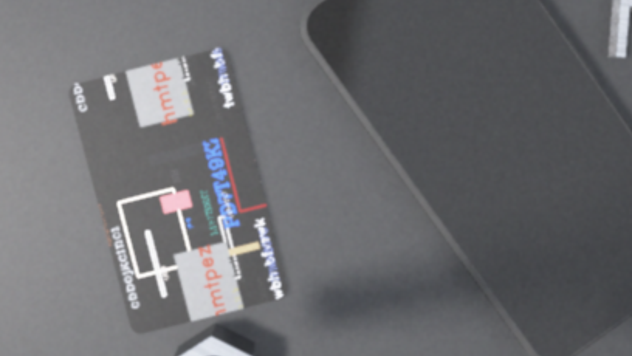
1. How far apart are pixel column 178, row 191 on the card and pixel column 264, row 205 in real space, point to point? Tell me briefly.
Somewhere around 29 millimetres.
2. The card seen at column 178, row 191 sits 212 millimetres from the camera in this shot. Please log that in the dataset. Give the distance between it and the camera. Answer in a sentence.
It's 212 millimetres, as stated.
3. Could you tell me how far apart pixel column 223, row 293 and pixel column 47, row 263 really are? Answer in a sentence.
I get 60 millimetres.
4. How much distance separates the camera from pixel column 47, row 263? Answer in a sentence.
It's 213 millimetres away.
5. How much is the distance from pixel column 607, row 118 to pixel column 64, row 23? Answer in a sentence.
It comes to 179 millimetres.
